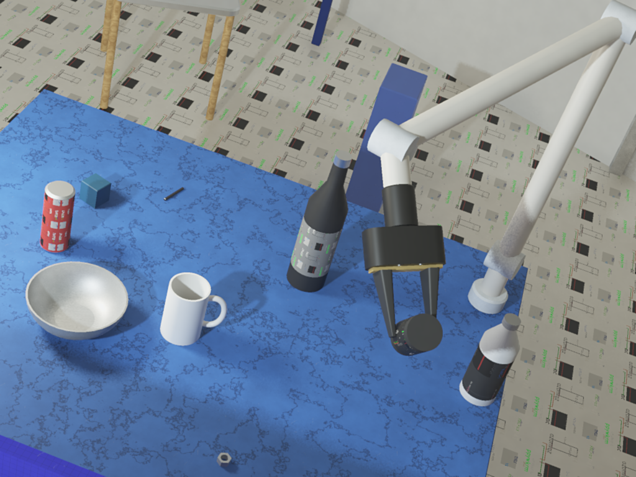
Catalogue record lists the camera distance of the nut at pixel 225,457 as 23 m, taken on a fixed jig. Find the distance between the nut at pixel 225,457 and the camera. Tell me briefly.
That 23 m doesn't fit this picture. I'd estimate 1.72 m.
